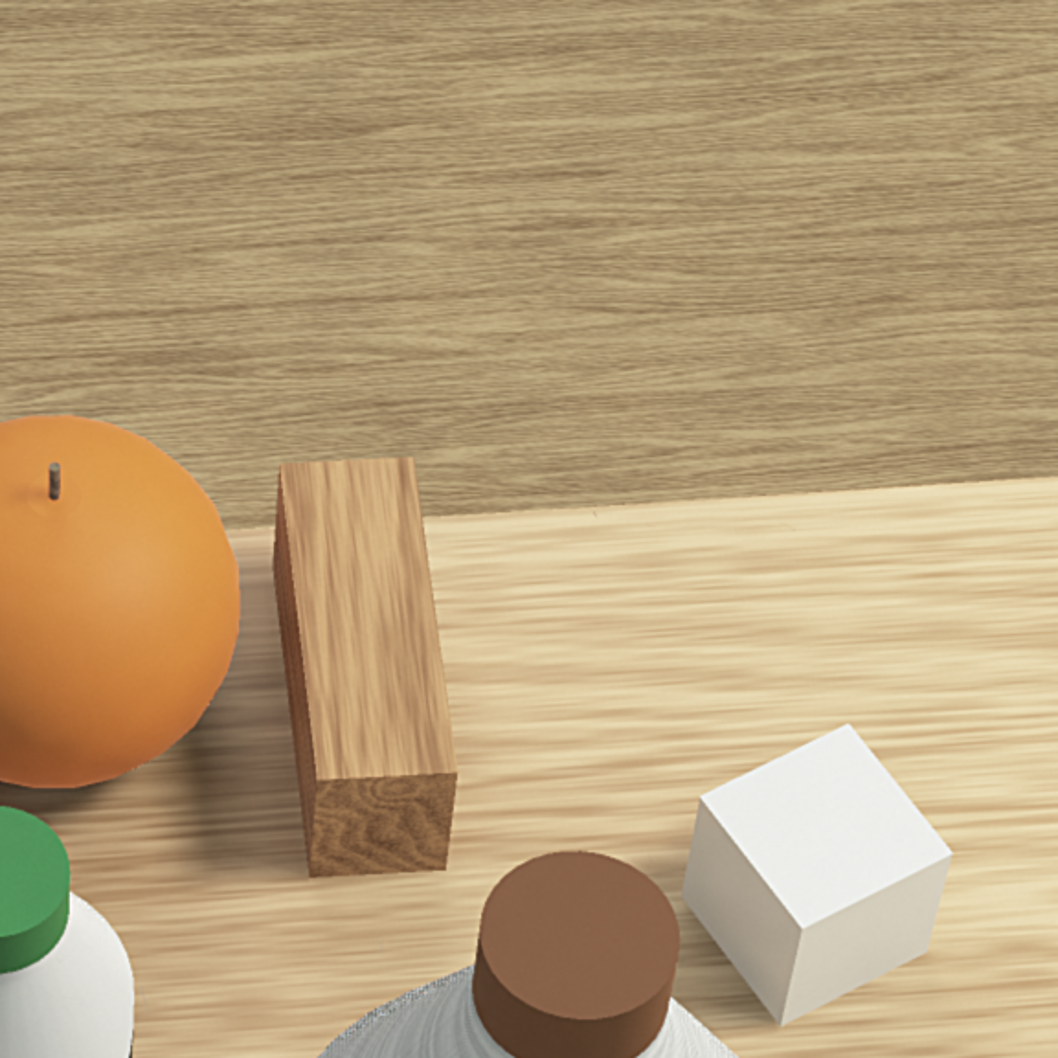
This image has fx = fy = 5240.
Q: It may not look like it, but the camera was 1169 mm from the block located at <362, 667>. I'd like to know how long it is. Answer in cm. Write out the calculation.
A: Distance from the camera ≈ 116.9 cm (from the question)
Edge pixels: (340, 462), (388, 872)
Apparent size = √((388 - 340)² + (872 - 462)²) = 413 px
Physical size = distance from the camera · apparent size / focal length = 116.9 · 413 / 5240 = 9.2 cm
